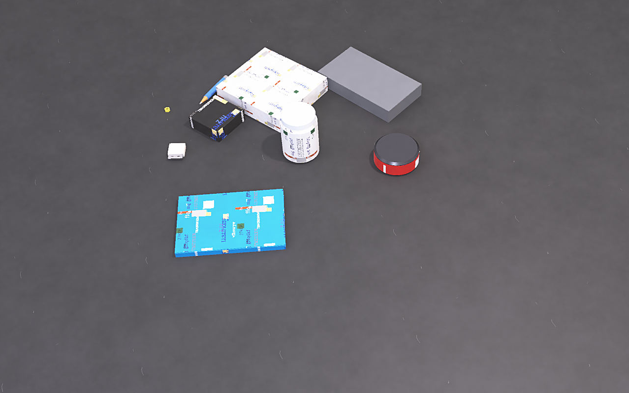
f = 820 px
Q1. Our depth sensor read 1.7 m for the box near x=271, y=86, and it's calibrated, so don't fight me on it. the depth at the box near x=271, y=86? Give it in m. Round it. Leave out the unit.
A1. 1.7

